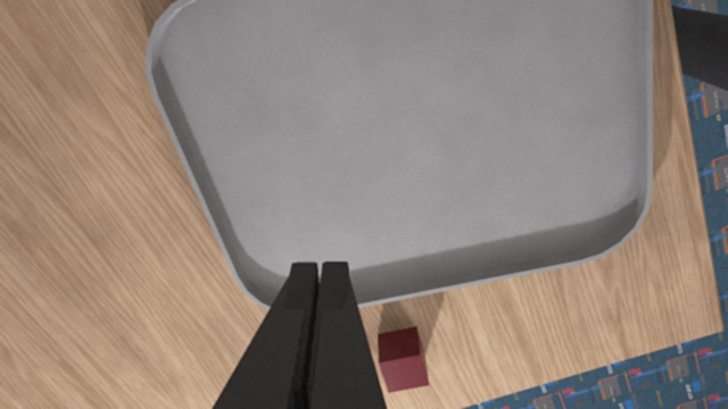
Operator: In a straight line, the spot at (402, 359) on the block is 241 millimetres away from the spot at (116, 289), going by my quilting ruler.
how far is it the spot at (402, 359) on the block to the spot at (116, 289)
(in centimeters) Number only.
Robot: 24.1
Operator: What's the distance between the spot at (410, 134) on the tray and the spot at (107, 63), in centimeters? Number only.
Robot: 20.7
